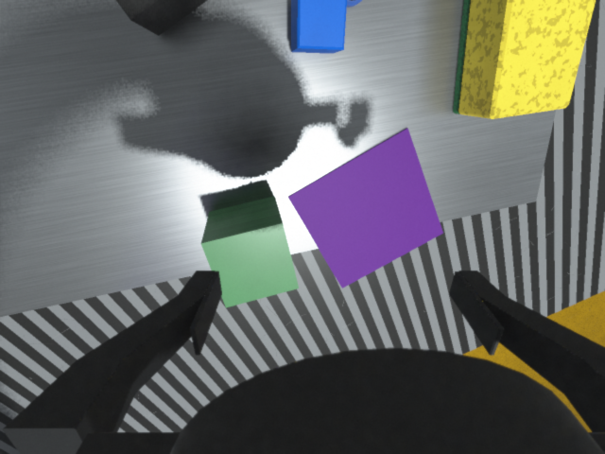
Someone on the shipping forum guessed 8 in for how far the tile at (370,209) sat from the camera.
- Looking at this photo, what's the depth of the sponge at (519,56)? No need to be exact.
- 7 in
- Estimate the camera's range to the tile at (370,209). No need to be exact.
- 10 in
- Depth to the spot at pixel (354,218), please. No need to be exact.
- 10 in
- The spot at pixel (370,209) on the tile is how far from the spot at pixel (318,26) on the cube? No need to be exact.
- 5 in
